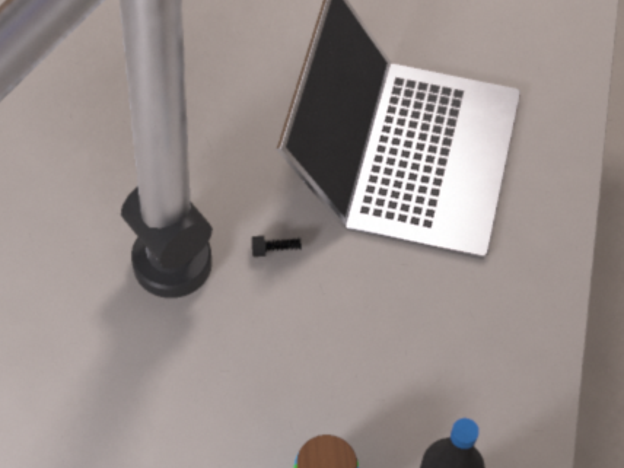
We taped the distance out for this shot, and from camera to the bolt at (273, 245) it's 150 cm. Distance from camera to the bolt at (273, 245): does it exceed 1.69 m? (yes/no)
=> No
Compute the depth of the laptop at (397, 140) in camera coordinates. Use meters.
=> 1.59 m
